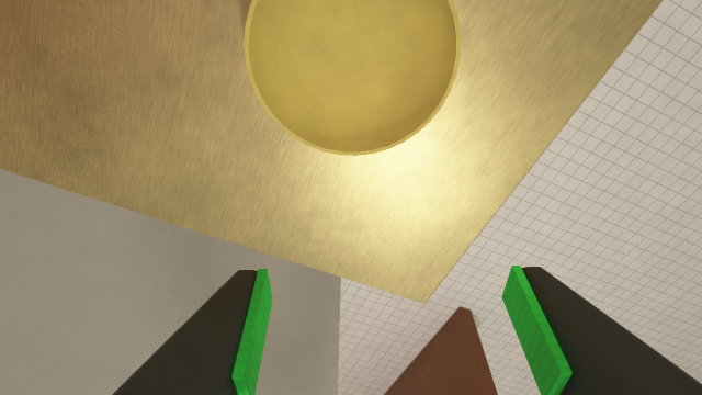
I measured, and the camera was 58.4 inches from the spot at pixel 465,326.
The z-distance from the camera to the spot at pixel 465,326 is 58.4 inches.
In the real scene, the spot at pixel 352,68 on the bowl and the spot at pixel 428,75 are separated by 2.6 inches, point to point.
